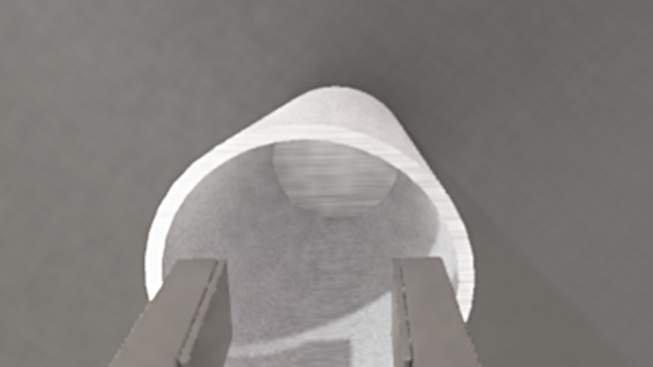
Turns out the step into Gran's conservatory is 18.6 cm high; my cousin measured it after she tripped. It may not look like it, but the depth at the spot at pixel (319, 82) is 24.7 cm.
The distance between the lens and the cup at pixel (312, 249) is 23.9 cm.
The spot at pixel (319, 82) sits 24.7 cm from the camera.
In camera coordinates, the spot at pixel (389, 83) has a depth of 24.5 cm.
